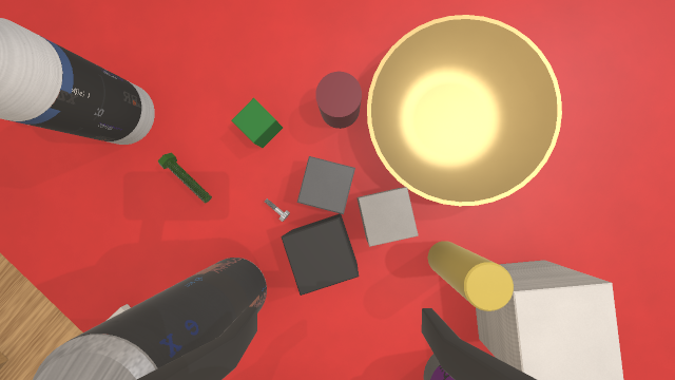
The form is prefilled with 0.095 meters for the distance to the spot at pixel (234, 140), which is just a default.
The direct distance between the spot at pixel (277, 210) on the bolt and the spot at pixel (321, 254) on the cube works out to 0.059 meters.
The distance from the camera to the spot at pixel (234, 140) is 0.234 meters.
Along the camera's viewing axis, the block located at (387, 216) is 0.194 meters out.
